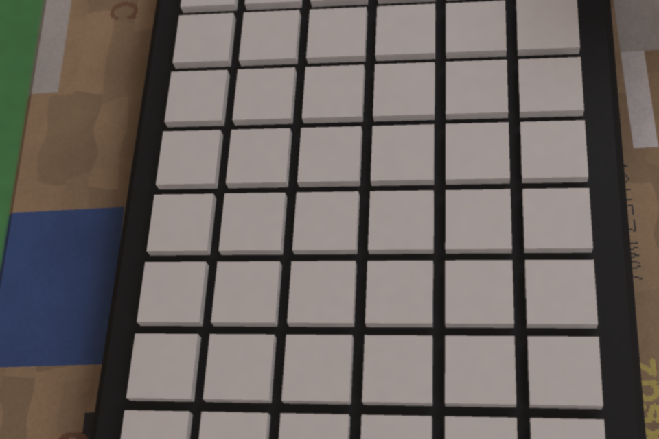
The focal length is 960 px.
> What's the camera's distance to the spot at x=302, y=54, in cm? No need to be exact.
The spot at x=302, y=54 sits 27 centimetres from the camera.
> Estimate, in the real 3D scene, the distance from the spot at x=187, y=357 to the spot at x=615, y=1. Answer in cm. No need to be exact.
In the real scene, the spot at x=187, y=357 and the spot at x=615, y=1 are separated by 16 centimetres, point to point.
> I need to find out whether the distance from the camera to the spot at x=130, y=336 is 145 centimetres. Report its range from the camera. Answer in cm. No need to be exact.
Seen from the camera, the spot at x=130, y=336 lies at a depth of 24 centimetres.
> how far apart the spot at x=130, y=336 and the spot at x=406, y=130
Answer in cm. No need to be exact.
The direct distance between the spot at x=130, y=336 and the spot at x=406, y=130 works out to 9 centimetres.
